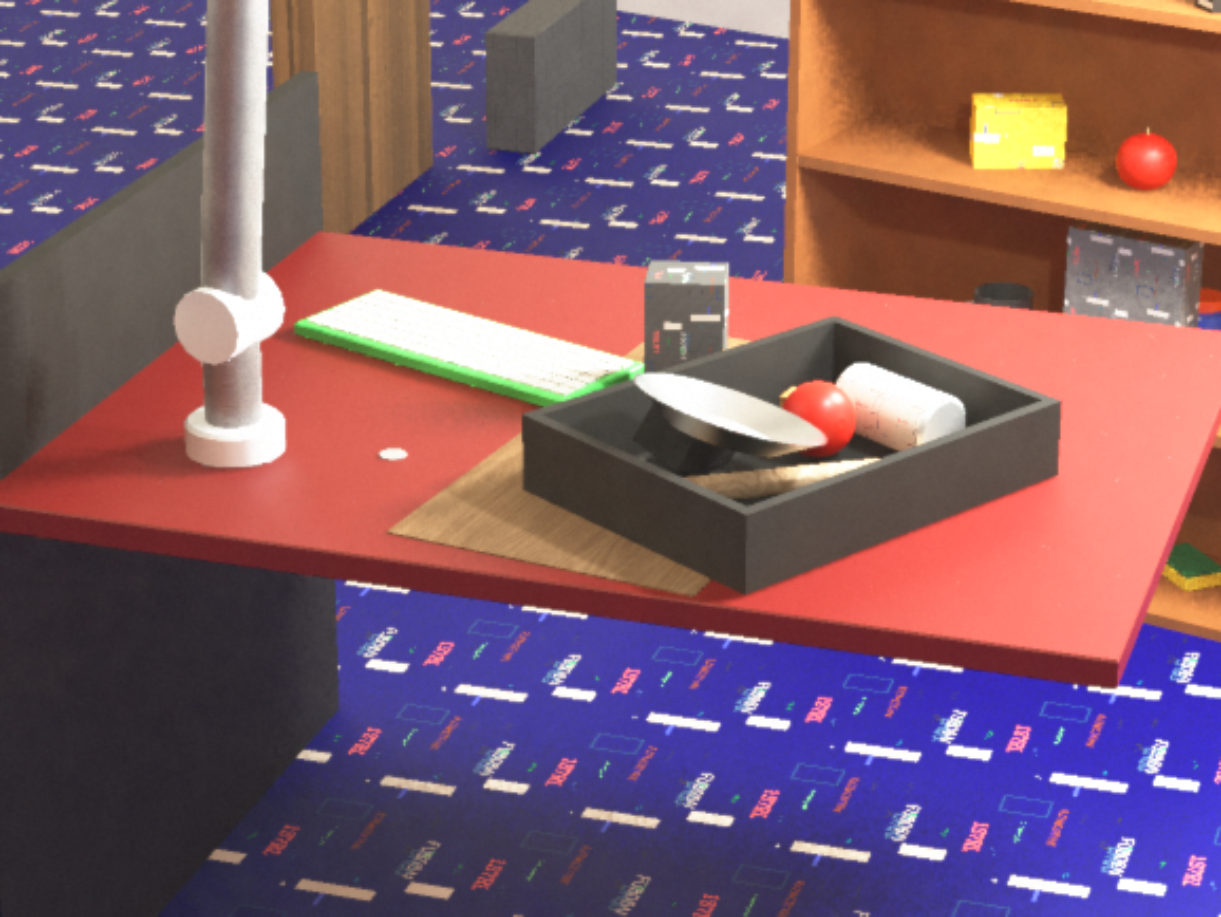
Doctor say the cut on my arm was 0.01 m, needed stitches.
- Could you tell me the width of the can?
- 0.06 m
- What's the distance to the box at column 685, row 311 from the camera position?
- 3.1 m
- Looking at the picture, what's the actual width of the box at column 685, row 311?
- 0.08 m
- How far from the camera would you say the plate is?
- 2.95 m
